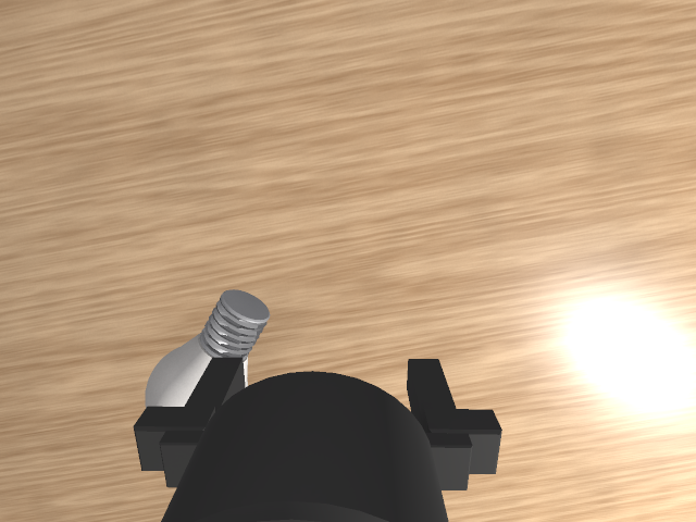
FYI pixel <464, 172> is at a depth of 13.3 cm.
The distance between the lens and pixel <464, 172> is 13.3 cm.
